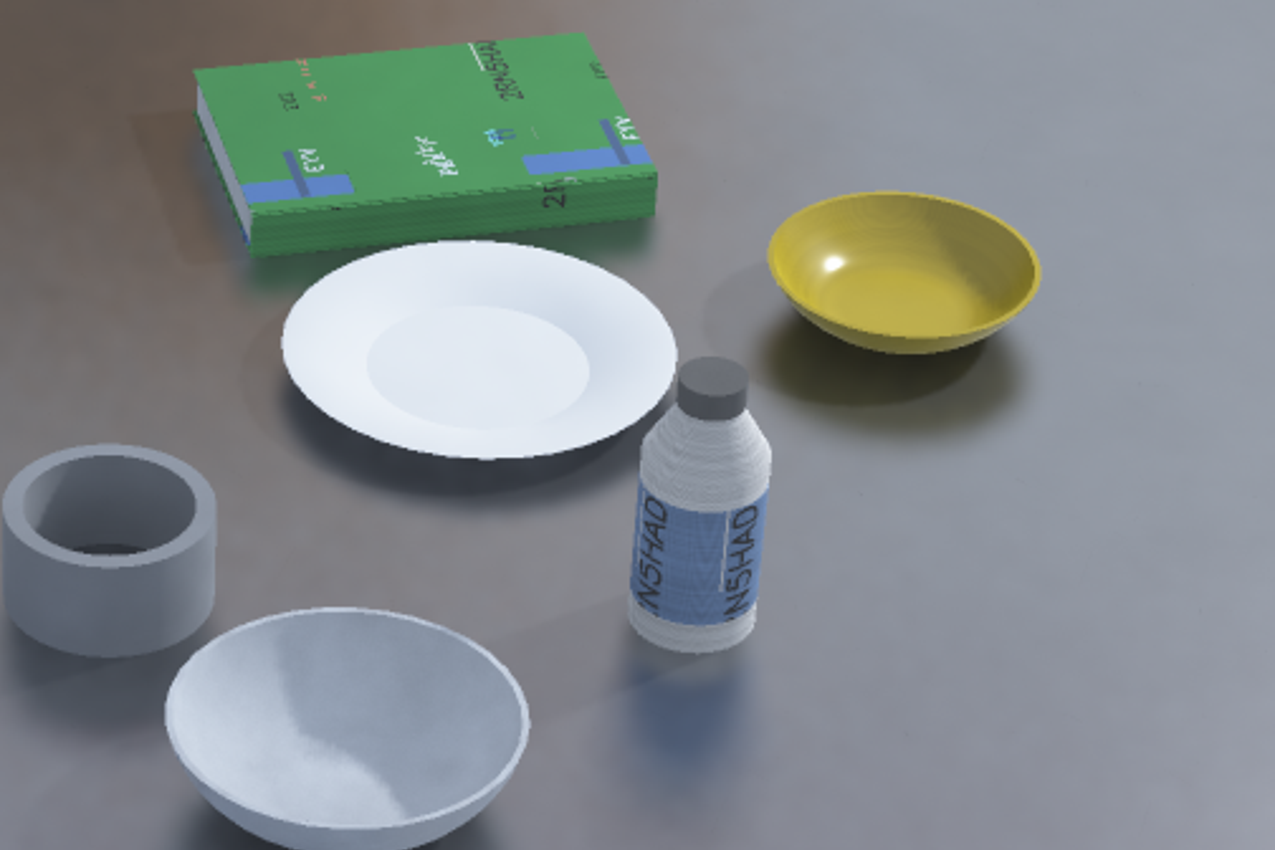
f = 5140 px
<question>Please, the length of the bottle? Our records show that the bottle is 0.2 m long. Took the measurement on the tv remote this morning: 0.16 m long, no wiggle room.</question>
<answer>It's 0.2 m long.</answer>
